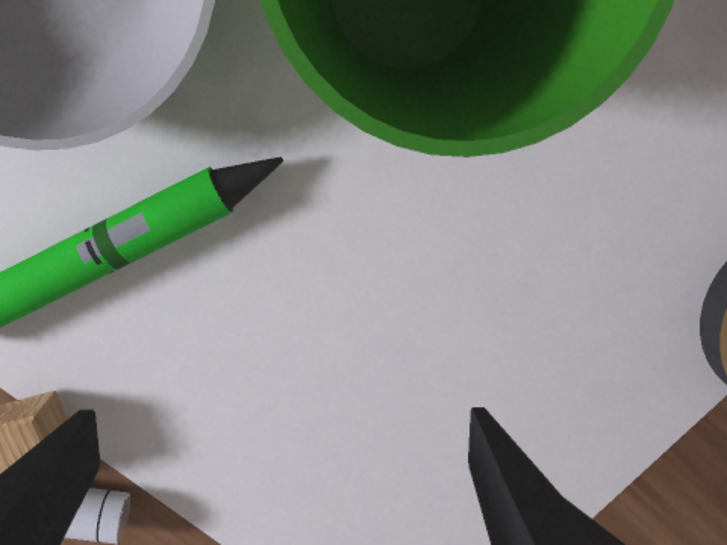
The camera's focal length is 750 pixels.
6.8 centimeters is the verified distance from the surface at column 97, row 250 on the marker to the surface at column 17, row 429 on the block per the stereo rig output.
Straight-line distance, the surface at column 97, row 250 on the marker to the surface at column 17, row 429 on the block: 6.8 centimeters.
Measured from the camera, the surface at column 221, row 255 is 26.2 centimeters away.
